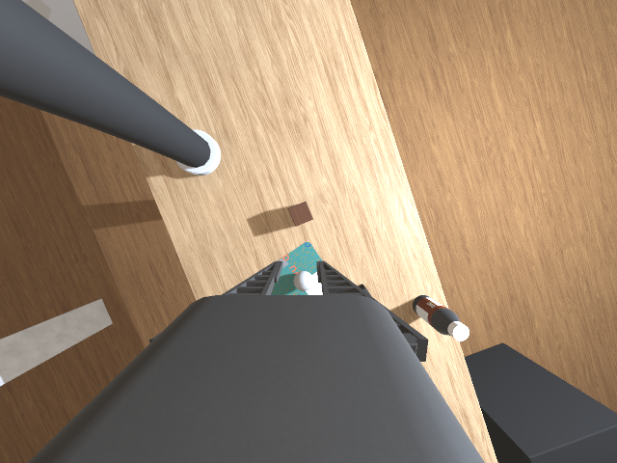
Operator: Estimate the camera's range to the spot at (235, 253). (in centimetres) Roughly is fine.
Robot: 47 centimetres
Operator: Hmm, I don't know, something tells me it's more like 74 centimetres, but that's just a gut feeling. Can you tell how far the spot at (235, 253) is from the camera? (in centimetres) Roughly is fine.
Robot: 47 centimetres
